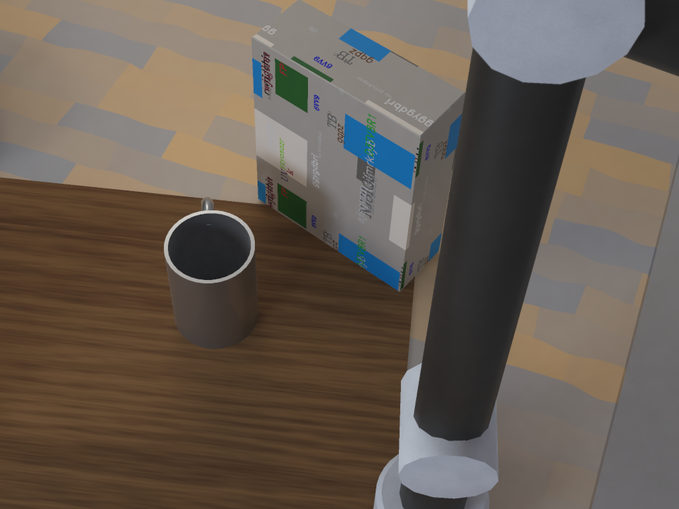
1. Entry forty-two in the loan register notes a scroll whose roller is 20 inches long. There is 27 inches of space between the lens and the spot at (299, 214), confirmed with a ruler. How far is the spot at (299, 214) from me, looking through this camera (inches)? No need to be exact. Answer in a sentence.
The camera is 27 inches from the spot at (299, 214).
